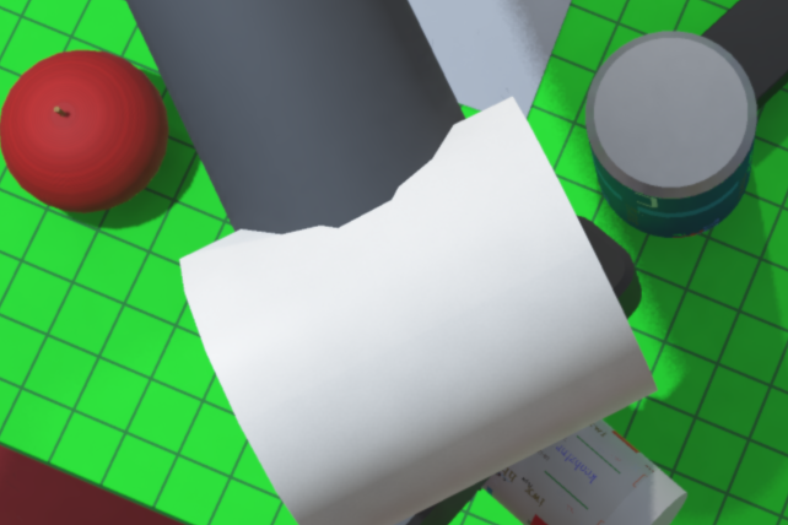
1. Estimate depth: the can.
926 mm.
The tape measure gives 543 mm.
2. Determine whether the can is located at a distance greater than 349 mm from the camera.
Yes.
